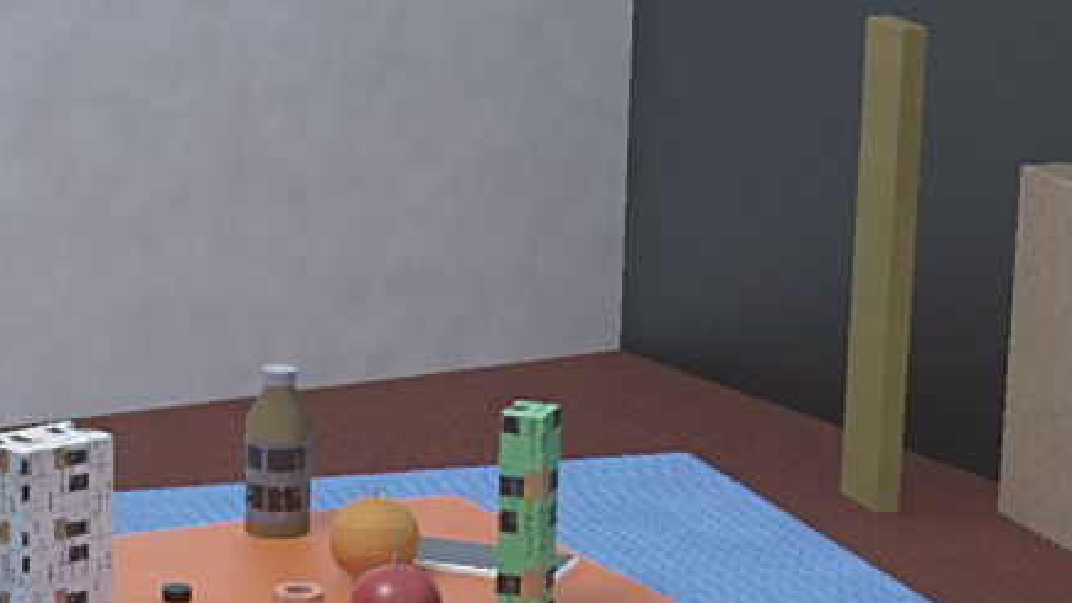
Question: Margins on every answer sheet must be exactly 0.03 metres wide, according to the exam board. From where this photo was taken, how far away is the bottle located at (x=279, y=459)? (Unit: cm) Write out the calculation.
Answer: Actual size ≈ 5.7 cm
Edges: (247, 451), (311, 451)
Size in pixels = 311 - 247 = 64 px
Focal length ≈ 3810 px
Depth = focal length * actual size / size in pixels = 3810 * 5.7 / 64 = 339.3 cm
